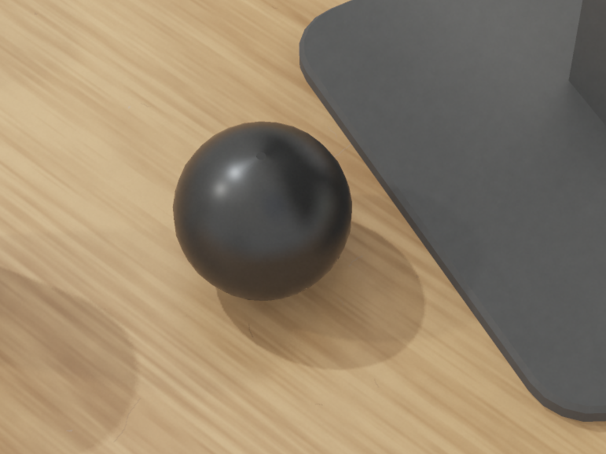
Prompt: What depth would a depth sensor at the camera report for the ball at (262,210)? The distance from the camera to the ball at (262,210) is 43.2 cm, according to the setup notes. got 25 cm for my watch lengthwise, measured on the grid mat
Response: The camera is 43.2 cm from the ball at (262,210).

